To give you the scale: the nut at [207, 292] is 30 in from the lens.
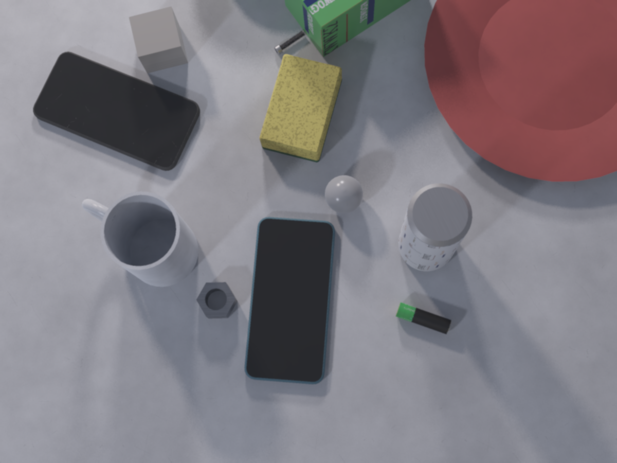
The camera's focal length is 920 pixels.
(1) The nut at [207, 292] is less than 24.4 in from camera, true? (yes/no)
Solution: no
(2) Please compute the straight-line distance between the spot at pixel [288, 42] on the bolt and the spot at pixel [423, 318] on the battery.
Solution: 10.7 in
